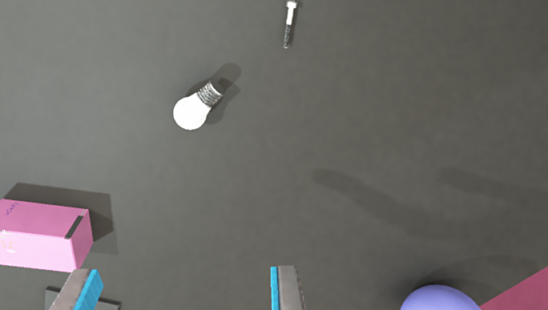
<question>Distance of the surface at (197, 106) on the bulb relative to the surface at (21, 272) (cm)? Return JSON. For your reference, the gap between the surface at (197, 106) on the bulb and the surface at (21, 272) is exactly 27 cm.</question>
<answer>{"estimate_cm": 27}</answer>
